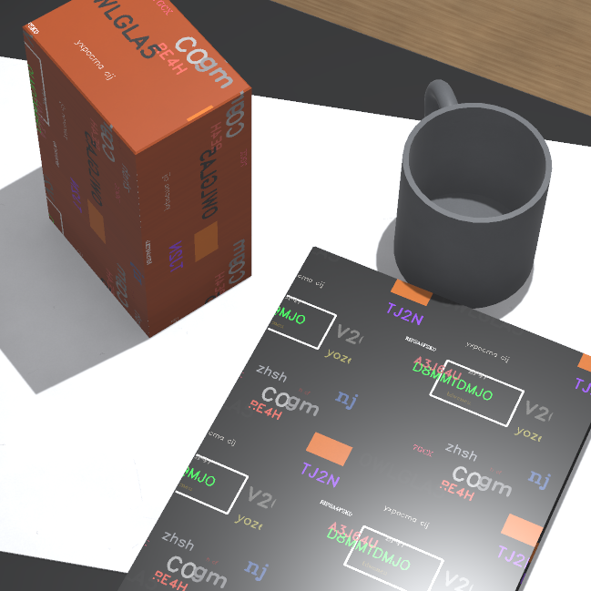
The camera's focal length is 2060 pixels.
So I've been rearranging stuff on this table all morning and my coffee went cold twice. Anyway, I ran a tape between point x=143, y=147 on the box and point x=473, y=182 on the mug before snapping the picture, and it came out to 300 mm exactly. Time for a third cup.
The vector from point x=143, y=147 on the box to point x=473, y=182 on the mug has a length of 300 mm.
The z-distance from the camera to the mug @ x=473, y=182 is 1397 mm.
